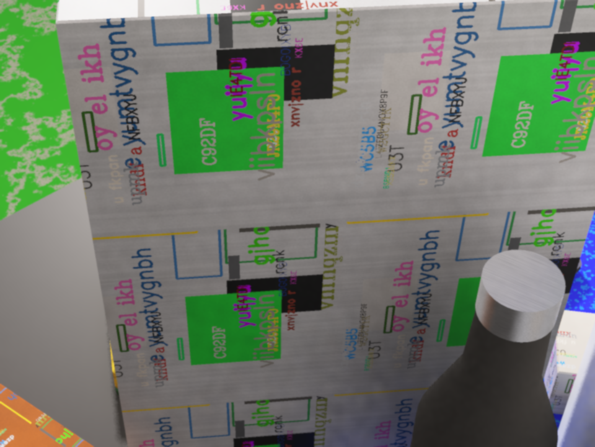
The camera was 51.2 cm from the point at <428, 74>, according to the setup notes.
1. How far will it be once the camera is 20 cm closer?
31.2 cm
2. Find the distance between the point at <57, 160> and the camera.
245.6 cm
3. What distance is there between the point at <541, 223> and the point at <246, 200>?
16.7 cm
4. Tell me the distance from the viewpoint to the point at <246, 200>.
55.9 cm
